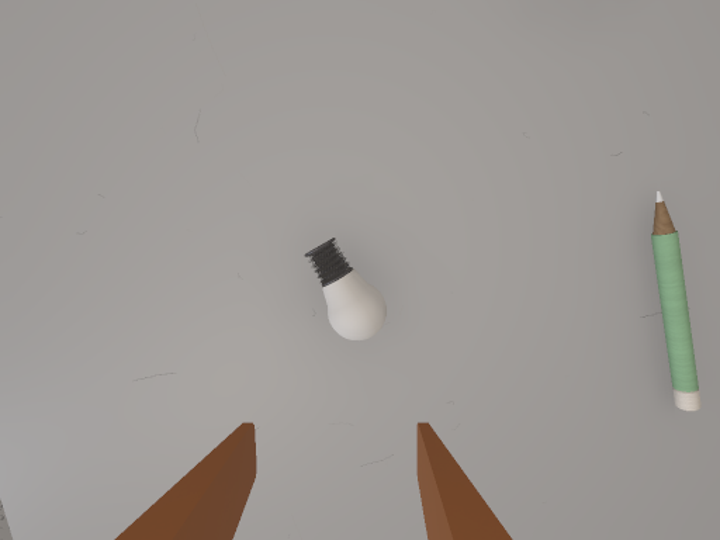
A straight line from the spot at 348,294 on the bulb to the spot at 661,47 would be 17.8 cm long.
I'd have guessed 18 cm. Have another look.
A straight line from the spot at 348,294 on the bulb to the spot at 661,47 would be 17.8 cm long.
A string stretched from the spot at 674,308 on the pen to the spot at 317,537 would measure 21.8 cm.
